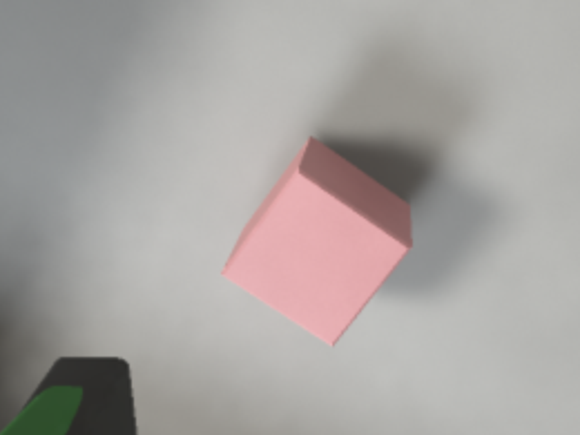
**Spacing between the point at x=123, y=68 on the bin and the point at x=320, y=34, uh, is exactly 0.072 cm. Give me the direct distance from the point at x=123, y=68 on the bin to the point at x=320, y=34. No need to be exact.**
I think there's been a mix-up: it looks like 6 cm, not 0.072 cm.

